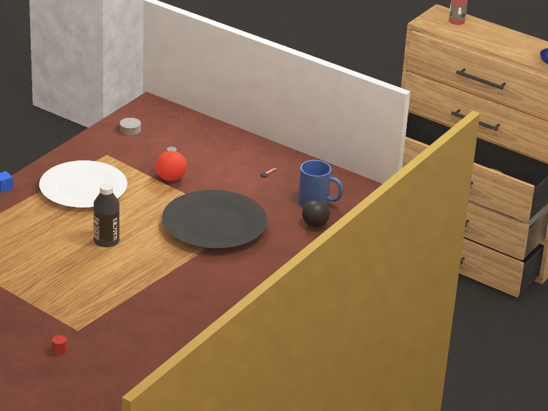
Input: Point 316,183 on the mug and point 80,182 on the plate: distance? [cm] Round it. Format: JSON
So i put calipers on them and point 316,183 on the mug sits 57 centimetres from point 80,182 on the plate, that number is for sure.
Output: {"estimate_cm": 57}
